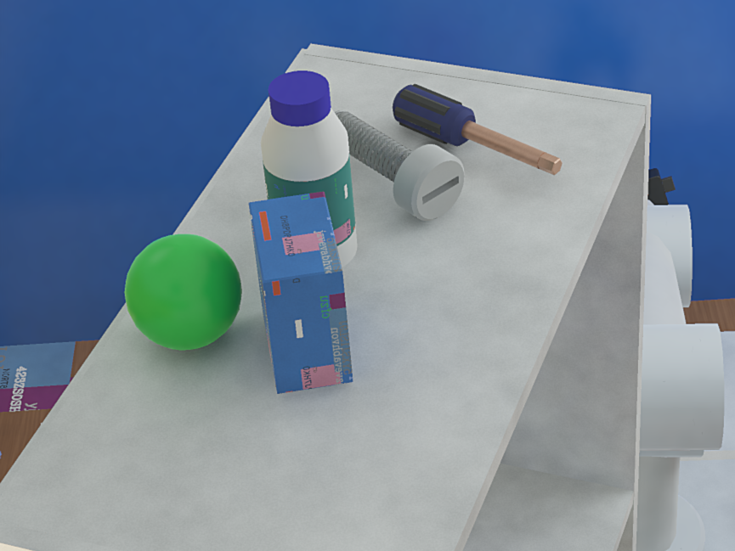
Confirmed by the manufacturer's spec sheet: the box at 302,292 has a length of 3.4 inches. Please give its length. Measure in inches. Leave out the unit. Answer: 3.4
